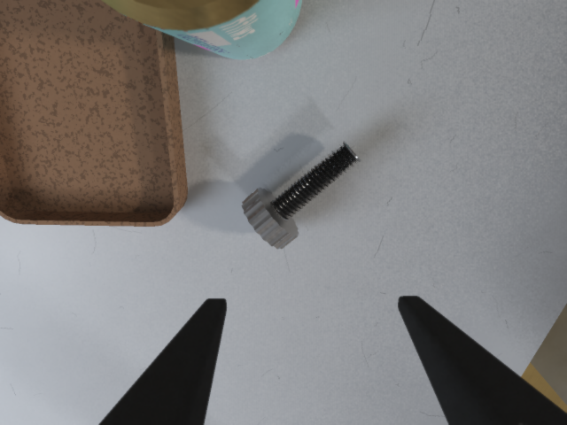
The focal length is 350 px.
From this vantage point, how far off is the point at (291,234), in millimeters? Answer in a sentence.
The z-distance from the camera to the point at (291,234) is 202 mm.
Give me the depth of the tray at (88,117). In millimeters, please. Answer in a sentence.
The camera sees the tray at (88,117) at a depth of 210 mm.
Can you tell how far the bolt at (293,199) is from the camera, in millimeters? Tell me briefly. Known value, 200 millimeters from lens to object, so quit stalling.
The bolt at (293,199) is at a depth of 200 mm.
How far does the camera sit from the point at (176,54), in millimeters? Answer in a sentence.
In camera coordinates, the point at (176,54) has a depth of 197 mm.
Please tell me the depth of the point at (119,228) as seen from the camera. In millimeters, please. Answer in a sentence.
The range from the camera to the point at (119,228) is 236 mm.
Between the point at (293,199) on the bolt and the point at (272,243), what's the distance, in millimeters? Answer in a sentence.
The vector from the point at (293,199) on the bolt to the point at (272,243) has a length of 28 mm.
